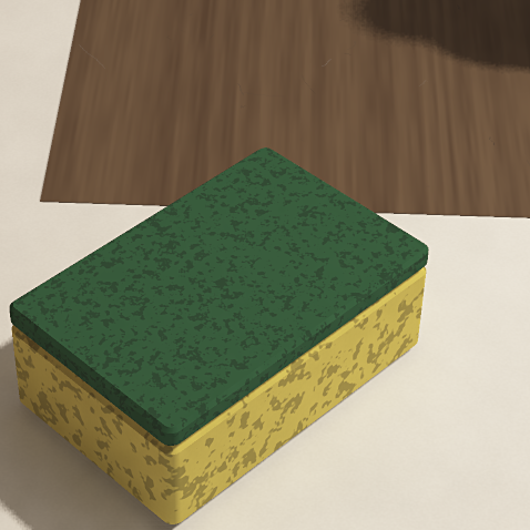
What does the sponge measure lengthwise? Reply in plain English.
The span of the sponge along its longest direction is 9.5 centimeters.

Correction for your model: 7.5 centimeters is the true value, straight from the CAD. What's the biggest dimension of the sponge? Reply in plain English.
The true length of the sponge, not its pixel size, is 7.5 centimeters.

